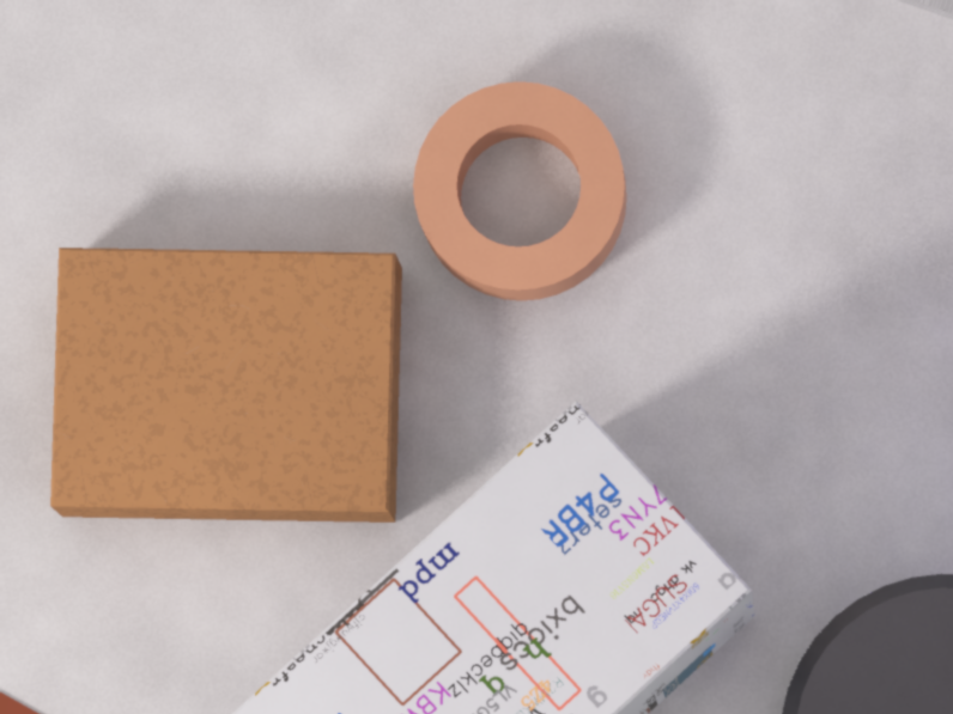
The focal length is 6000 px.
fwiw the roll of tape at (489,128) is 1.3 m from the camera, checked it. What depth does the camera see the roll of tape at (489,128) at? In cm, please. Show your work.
Distance ≈ 130.0 cm, as given
So the depth is 130.0 cm.
